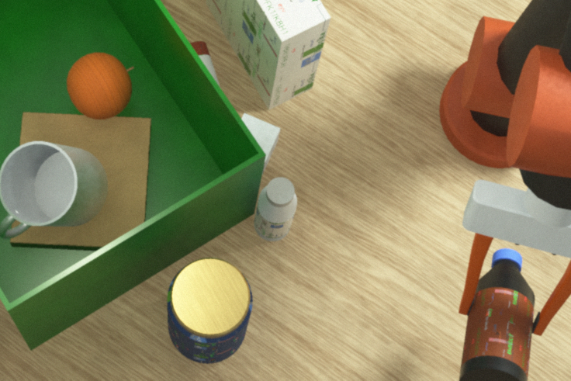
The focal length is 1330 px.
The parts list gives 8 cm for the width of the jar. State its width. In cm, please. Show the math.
Physical size = 8.0 cm (as stated)
Answer: 8.0 cm
